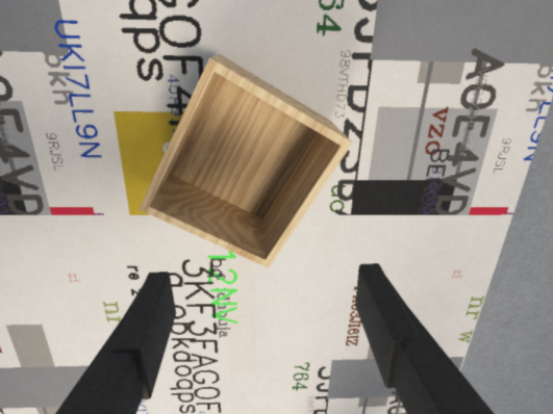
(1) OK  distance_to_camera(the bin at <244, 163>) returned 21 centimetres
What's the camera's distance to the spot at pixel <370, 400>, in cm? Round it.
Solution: 31
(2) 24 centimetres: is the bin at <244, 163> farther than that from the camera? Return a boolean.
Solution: false
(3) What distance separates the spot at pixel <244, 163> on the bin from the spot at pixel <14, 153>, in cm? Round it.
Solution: 13
